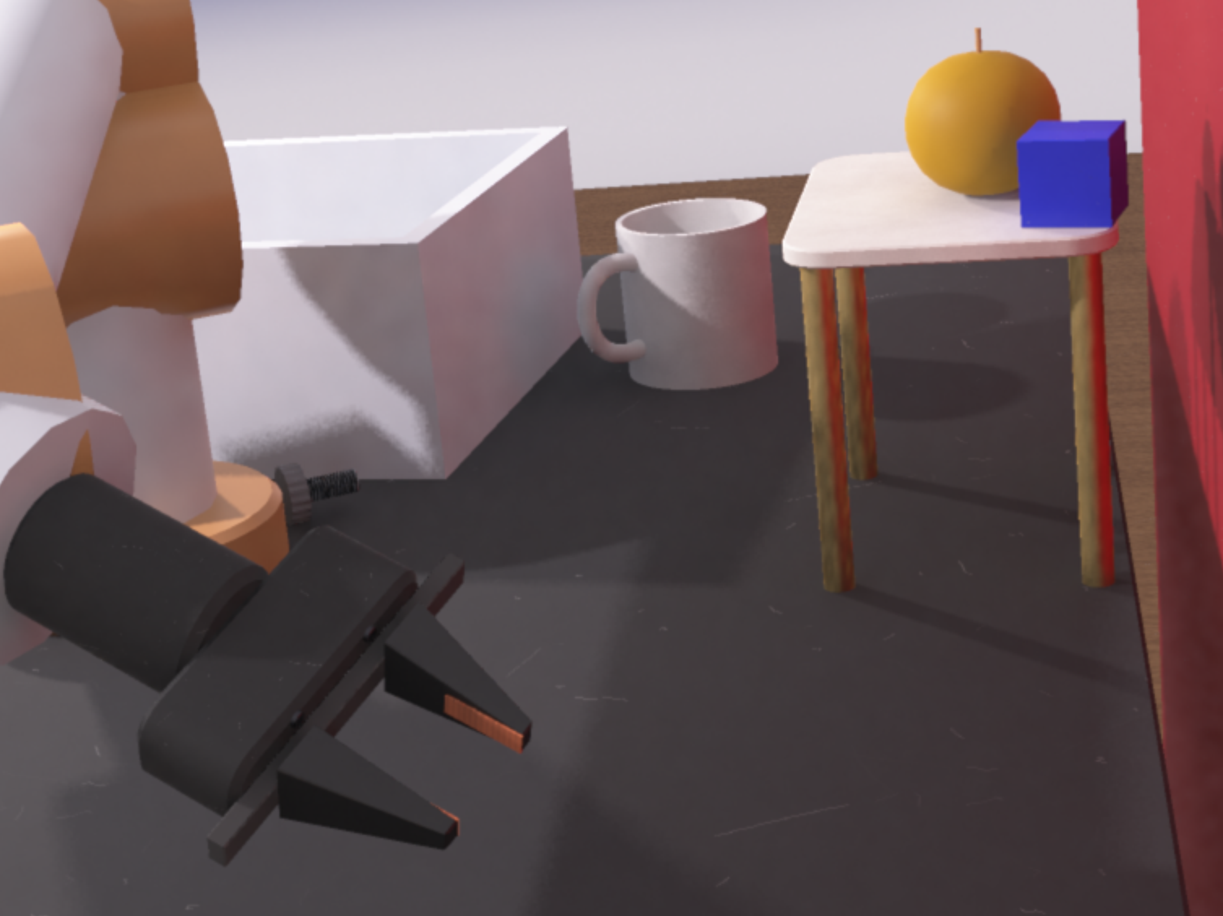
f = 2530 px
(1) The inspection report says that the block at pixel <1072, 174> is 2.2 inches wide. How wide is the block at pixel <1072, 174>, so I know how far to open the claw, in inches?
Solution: 2.2 inches
